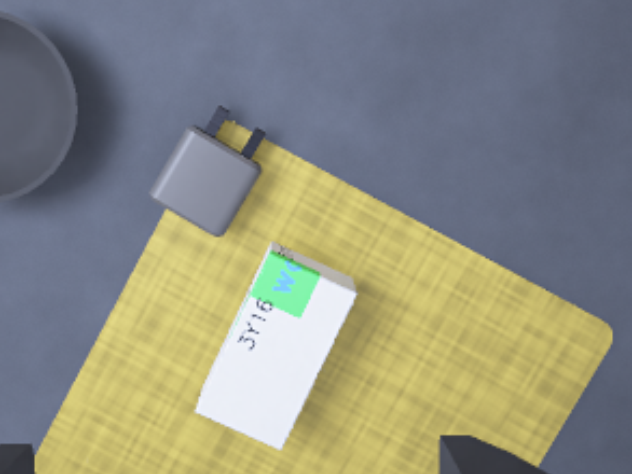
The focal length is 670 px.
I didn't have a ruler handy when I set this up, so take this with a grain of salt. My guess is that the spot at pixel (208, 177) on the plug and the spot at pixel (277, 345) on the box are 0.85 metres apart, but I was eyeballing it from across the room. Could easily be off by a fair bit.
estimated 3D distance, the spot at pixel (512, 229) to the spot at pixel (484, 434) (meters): 0.12
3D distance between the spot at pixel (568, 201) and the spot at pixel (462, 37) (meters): 0.11
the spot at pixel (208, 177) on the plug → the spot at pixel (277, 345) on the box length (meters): 0.09
